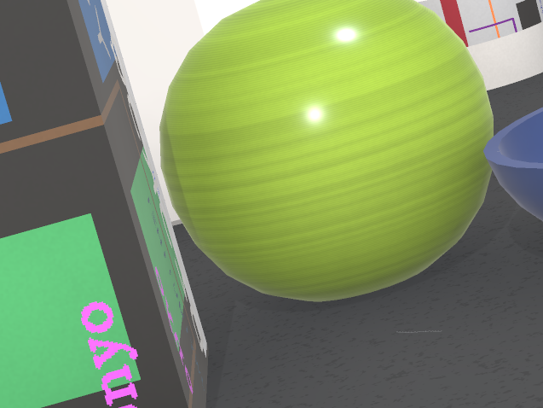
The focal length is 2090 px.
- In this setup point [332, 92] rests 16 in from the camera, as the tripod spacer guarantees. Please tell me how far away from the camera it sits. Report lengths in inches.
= 16
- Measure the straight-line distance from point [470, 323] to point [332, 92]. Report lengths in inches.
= 2
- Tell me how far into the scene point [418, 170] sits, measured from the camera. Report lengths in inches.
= 16
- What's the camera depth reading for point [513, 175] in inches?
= 15
